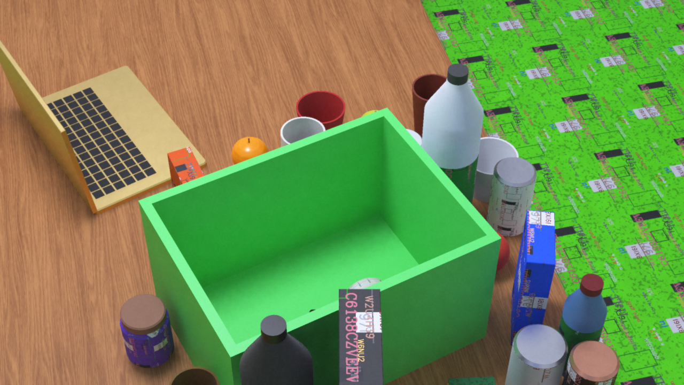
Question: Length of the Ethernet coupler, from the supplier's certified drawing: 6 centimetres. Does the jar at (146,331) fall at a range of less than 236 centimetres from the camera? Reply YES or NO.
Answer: YES

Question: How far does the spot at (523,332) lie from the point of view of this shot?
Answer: roughly 151 centimetres

